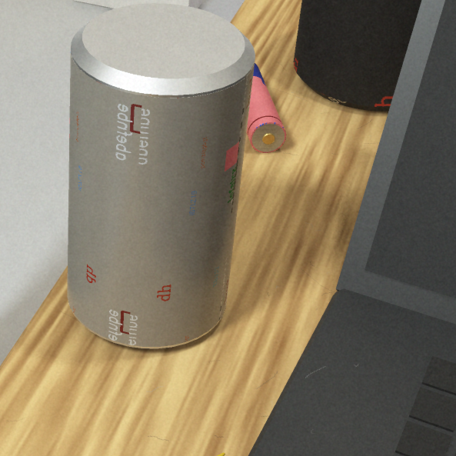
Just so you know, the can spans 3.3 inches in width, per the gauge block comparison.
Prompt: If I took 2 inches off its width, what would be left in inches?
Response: 1.3 inches

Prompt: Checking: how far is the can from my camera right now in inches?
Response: 21 inches

